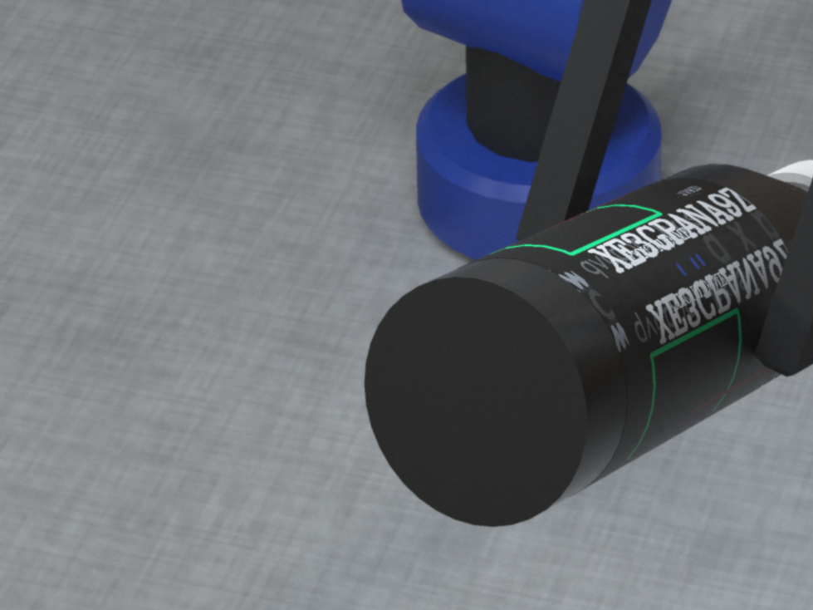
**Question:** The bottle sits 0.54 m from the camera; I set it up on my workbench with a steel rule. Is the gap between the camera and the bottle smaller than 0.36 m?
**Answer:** No.

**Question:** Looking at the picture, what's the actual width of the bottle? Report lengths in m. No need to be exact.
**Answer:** 0.04

